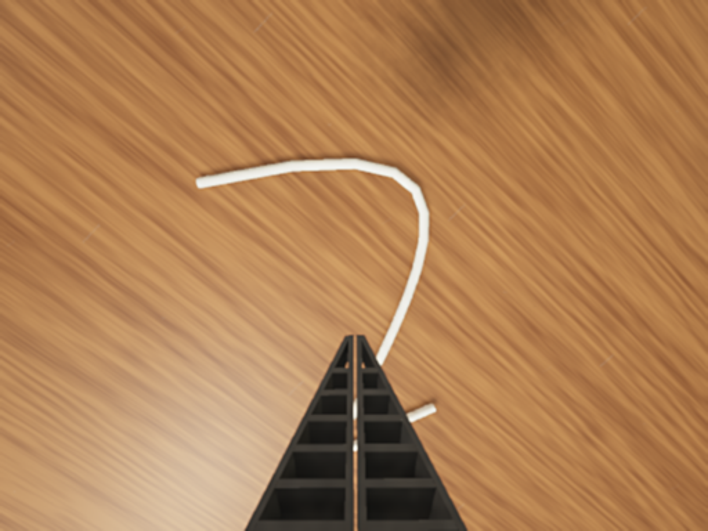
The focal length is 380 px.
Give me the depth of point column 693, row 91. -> 24.7 cm
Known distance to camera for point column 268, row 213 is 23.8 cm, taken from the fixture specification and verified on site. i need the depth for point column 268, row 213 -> 23.8 cm
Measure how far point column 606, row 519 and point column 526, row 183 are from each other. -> 28.2 cm
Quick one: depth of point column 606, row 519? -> 30.8 cm
